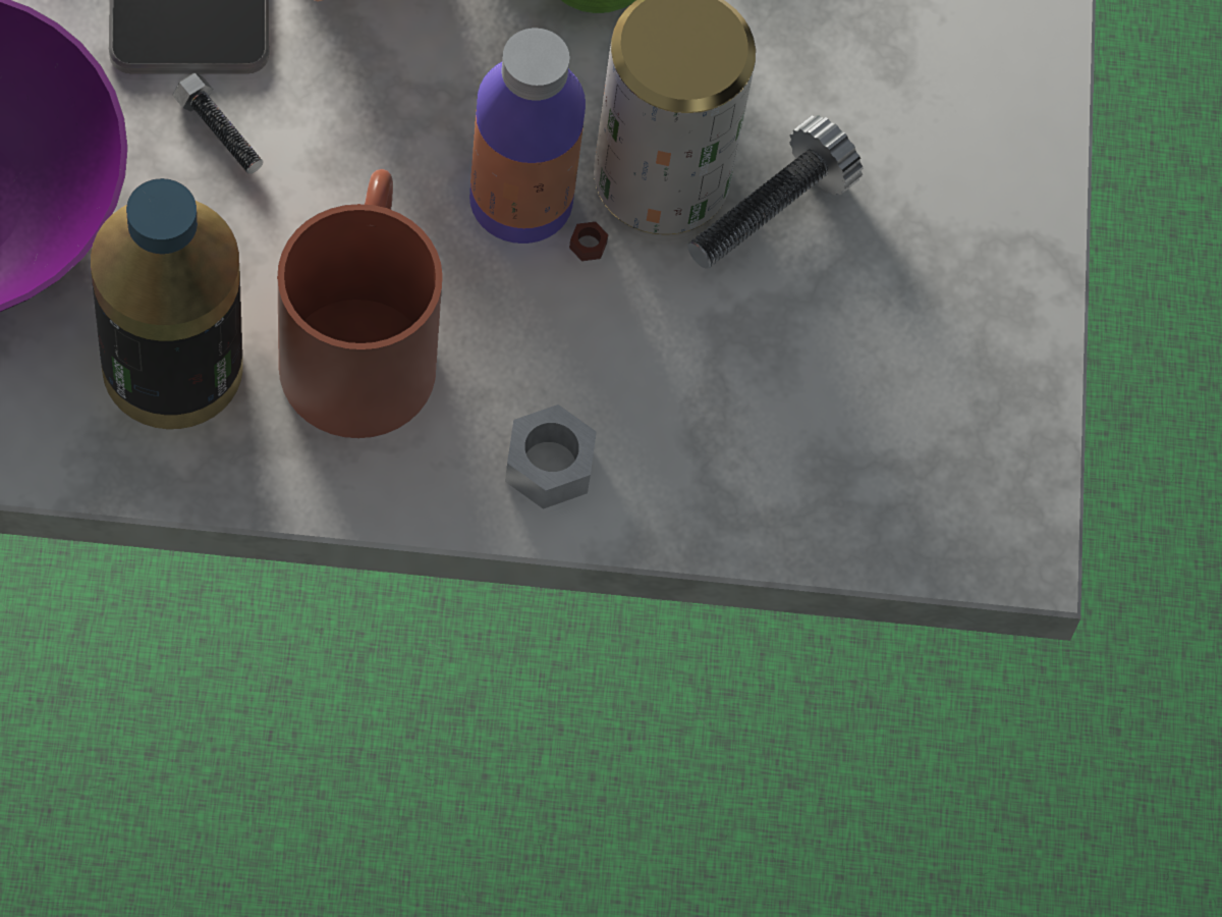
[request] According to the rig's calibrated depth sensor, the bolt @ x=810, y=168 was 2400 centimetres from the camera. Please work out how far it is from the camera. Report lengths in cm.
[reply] I think there's been a mix-up: it looks like 179 centimetres, not 2400 centimetres.
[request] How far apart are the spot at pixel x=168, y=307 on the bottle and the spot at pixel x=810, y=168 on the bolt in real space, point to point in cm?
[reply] ~33 centimetres.
